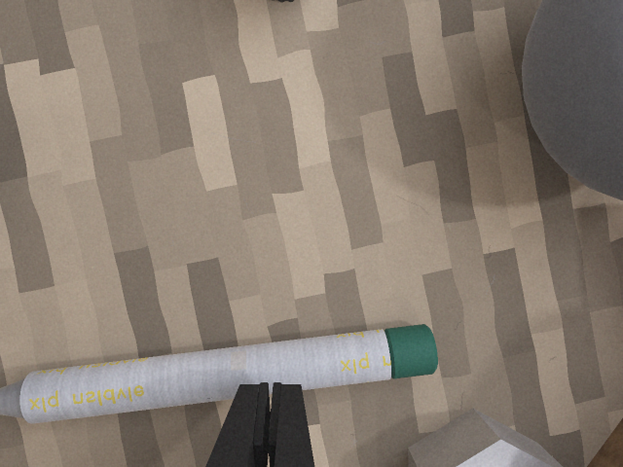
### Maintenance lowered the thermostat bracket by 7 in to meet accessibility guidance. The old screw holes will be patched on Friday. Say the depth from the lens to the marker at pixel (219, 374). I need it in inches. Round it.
5

